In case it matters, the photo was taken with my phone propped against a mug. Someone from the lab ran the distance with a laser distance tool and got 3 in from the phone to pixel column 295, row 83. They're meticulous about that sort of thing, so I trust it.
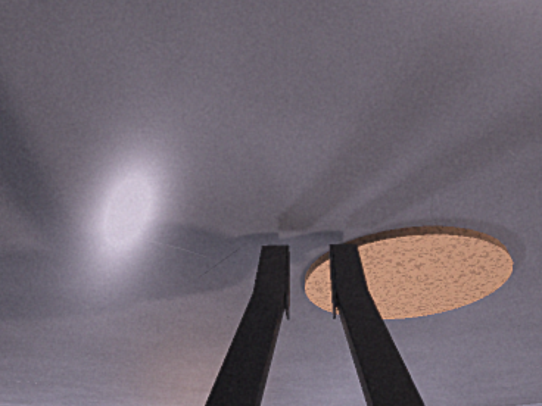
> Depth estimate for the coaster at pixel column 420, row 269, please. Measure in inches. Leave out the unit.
6
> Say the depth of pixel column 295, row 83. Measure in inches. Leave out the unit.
3
